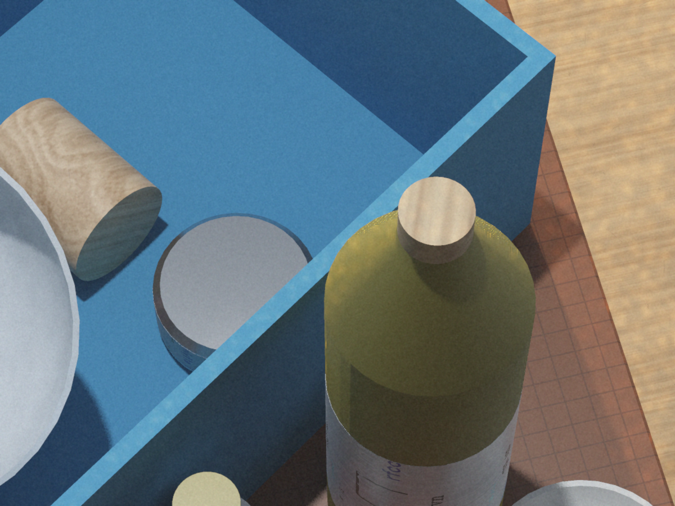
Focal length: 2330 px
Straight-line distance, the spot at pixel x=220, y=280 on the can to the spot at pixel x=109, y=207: 6.8 cm.
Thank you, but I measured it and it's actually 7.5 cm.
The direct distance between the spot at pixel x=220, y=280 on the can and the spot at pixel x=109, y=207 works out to 7.5 cm.
